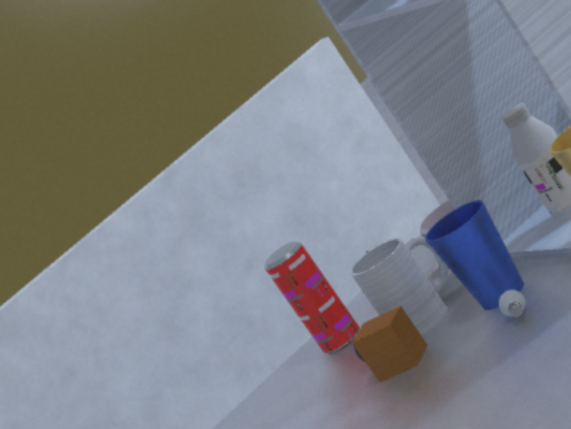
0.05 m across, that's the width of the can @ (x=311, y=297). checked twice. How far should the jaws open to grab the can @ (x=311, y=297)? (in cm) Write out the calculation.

Real size = 5.0 cm (your figure)
No estimate is needed, so the answer is 5.0 cm.
